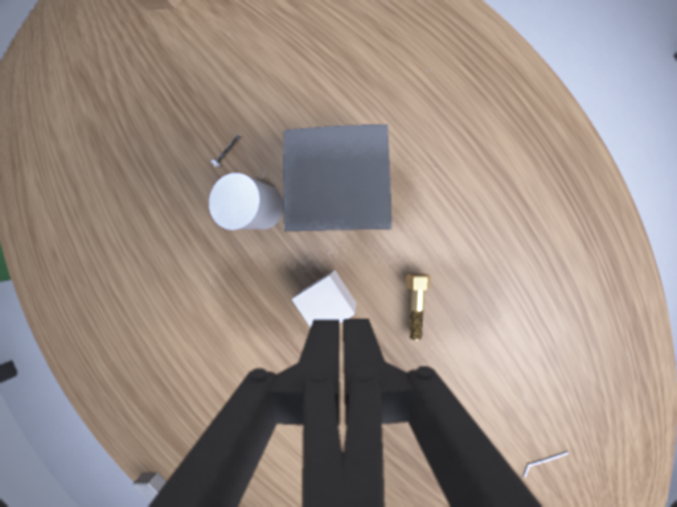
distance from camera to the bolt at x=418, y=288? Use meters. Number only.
0.155

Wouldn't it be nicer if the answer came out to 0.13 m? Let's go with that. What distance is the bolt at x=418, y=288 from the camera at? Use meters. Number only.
0.155

